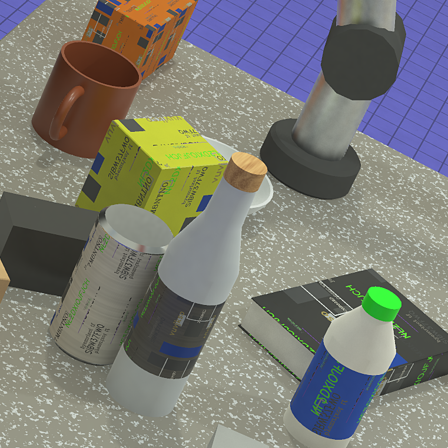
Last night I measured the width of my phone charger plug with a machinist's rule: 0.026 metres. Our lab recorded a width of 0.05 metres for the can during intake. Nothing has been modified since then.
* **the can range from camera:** 1.58 metres
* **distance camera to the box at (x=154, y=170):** 1.72 metres
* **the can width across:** 0.05 metres
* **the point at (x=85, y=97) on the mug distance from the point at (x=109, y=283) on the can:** 0.28 metres
